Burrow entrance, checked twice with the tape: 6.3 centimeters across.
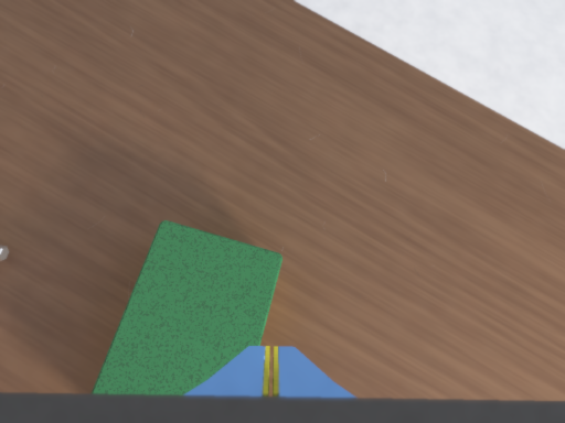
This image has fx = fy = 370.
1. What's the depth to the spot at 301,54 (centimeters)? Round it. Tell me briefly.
29 centimeters.
